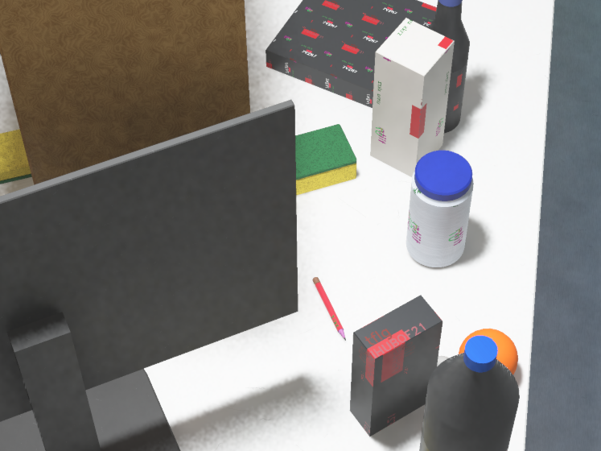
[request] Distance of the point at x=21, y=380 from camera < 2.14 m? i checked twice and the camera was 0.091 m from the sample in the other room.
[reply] Yes.
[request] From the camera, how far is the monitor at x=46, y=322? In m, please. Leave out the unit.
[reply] 1.36
